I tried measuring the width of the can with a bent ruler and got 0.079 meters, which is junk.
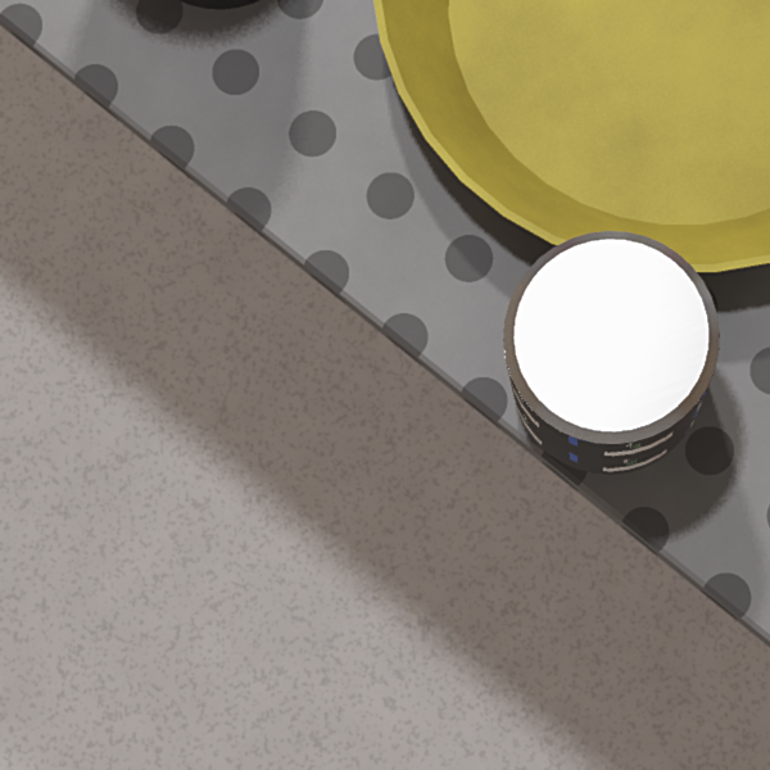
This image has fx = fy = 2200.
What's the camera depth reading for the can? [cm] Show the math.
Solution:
True size ≈ 7.3 cm
Endpoints: (507, 310), (704, 391)
Size in pixels = √((704 − 507)² + (391 − 310)²) = 213 px
Depth = focal length × true size ÷ size in pixels = 2200 × 7.3 ÷ 213 = 75.4 cm
